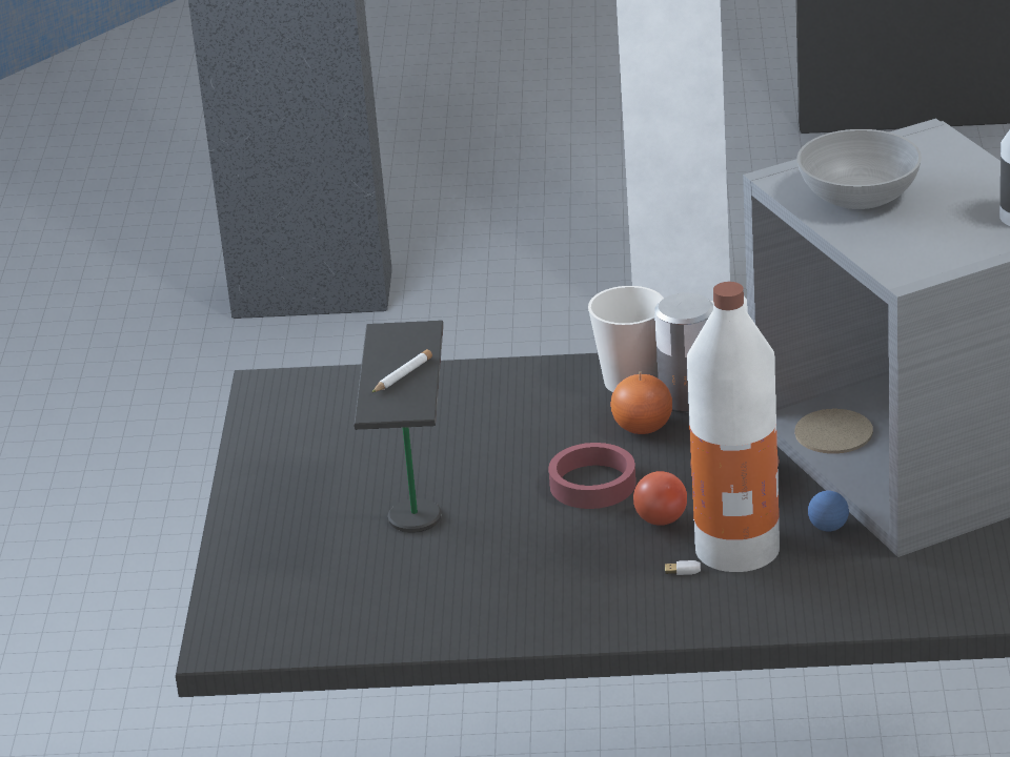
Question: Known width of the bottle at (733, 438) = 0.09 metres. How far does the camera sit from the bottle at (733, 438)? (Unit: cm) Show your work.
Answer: True size = 9.0 cm (from the question)
Opposite edges: (691, 428), (776, 425)
Size in the image = √((776 − 691)² + (428 − 425)²) = 85 px
Focal length ≈ 2980 px
Distance from the camera = focal length × true size / size in the image = 2980 × 9.0 / 85 = 315.5 cm
